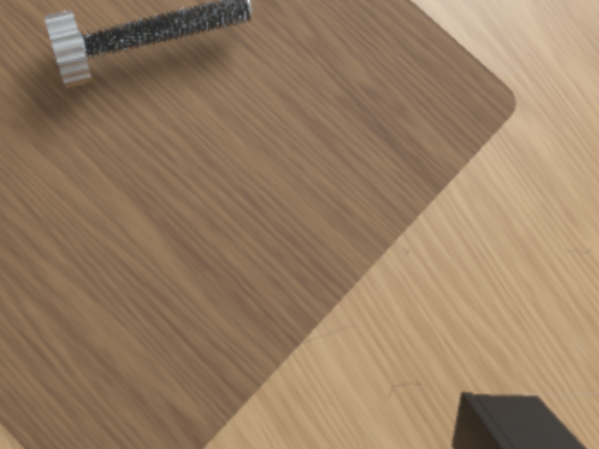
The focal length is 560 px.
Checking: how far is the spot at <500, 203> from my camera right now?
22.1 cm
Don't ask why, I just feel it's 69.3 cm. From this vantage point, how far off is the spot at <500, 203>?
22.1 cm
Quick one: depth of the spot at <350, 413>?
19 cm
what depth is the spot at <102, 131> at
19.1 cm
